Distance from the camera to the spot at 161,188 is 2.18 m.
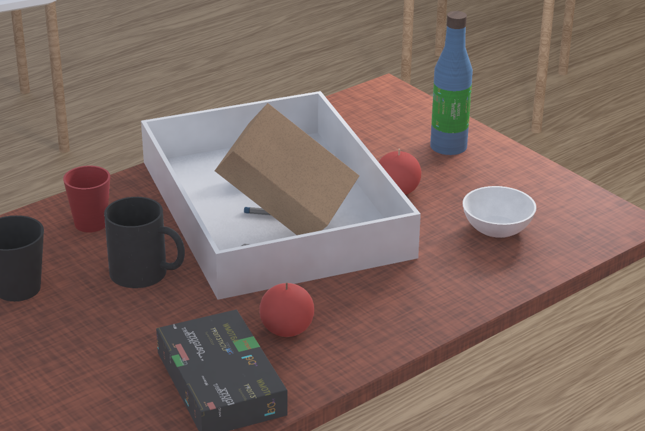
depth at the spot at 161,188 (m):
2.18
